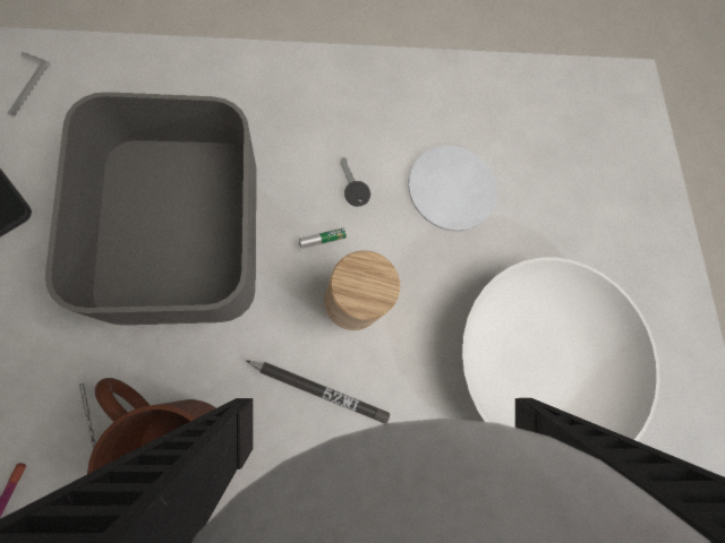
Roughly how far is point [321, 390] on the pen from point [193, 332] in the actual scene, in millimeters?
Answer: 124
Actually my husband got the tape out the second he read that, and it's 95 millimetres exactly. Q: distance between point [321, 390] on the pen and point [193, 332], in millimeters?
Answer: 95
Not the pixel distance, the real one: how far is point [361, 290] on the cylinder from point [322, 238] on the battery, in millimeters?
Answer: 74
